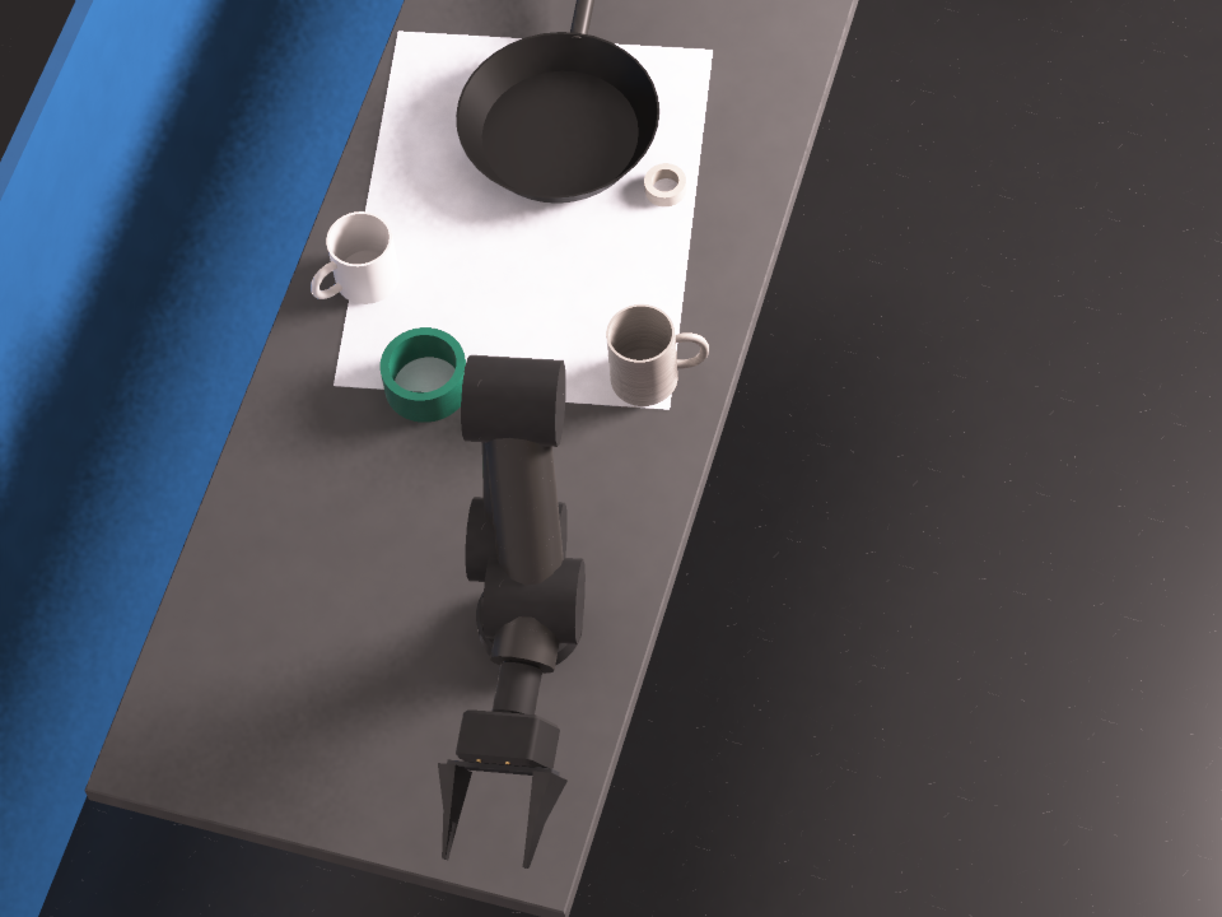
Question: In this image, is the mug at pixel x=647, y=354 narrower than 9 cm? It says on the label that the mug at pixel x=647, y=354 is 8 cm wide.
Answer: Yep.

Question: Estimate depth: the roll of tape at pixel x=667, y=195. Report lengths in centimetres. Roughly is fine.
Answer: 285

